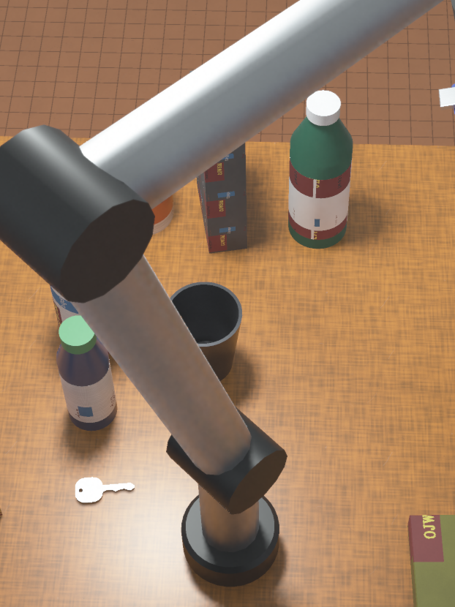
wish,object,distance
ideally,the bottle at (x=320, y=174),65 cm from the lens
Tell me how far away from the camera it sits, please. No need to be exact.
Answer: 128 cm
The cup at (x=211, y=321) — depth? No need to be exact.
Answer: 129 cm
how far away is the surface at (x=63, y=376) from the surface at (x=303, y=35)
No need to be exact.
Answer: 51 cm
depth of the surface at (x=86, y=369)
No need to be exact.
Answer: 119 cm
